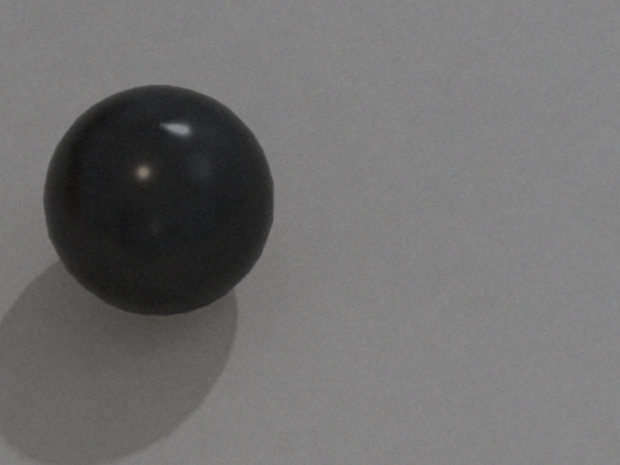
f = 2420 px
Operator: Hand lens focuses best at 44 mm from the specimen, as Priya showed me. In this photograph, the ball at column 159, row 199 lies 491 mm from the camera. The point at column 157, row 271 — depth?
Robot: approx. 496 mm
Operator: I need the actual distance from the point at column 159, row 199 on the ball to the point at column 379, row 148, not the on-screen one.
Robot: approx. 82 mm
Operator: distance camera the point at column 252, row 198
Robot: approx. 502 mm
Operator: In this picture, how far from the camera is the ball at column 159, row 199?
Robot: 491 mm
